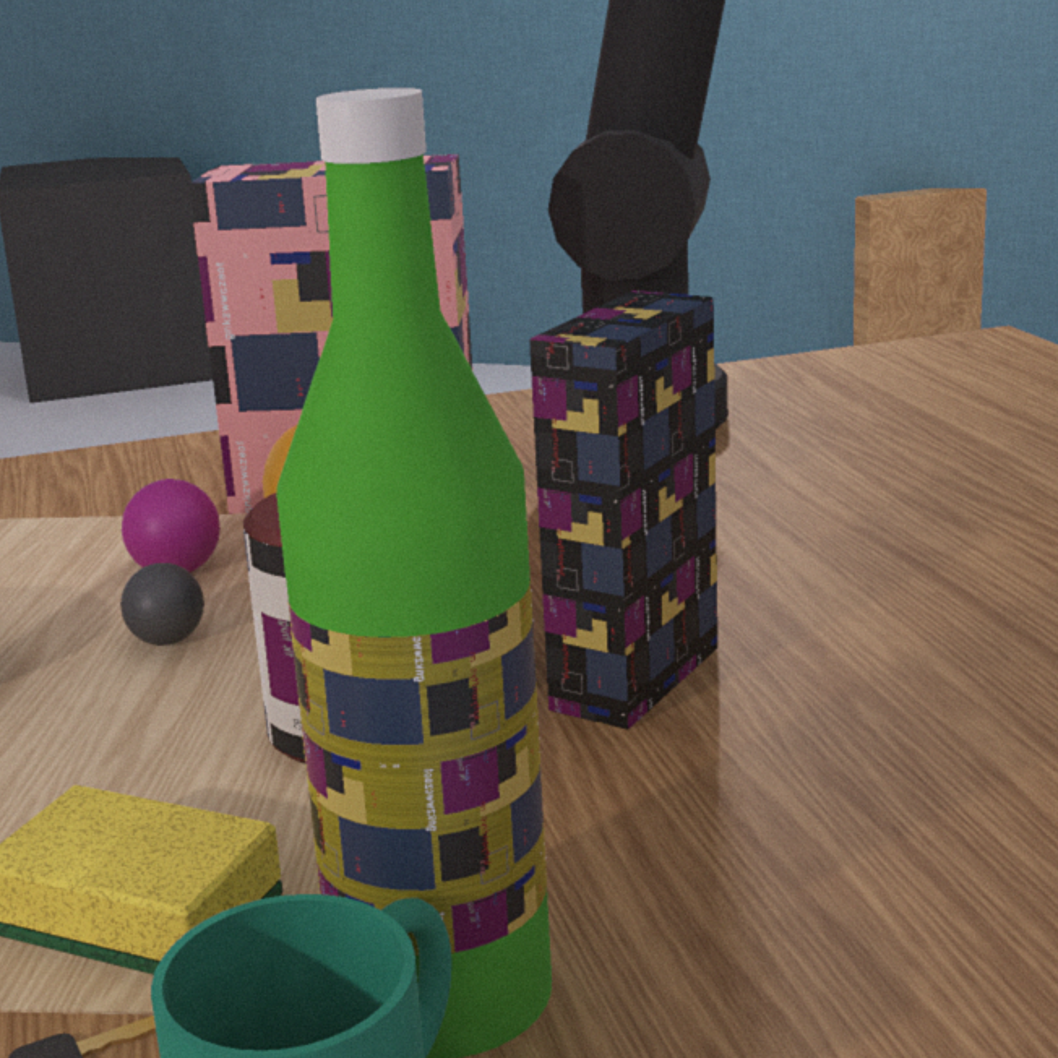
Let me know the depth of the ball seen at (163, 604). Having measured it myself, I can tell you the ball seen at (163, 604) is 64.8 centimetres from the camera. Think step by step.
Distance ≈ 64.8 cm (given)
Answer: 64.8 cm
